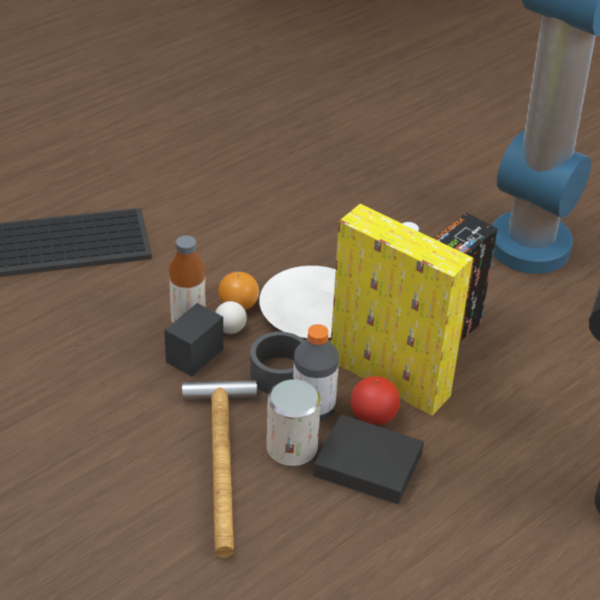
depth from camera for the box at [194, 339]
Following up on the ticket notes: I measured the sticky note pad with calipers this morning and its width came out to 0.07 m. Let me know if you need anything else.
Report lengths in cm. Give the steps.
Physical span ≈ 11.2 cm
Edges: (166, 363), (221, 315)
Span in the image = √((221 − 166)² + (363 − 315)²) = 73 px
Focal length ≈ 1280 px
Distance from the camera = focal length × physical span / span in the image = 1280 × 11.2 / 73 = 196.4 cm
